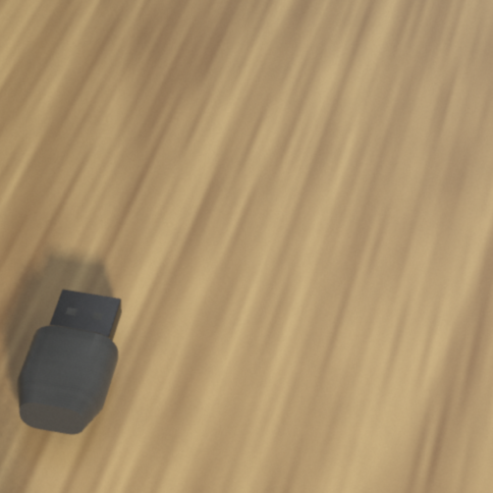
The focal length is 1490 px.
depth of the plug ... 276 millimetres.
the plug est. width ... 17 millimetres.
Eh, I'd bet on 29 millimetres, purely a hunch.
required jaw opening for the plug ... 17 millimetres.
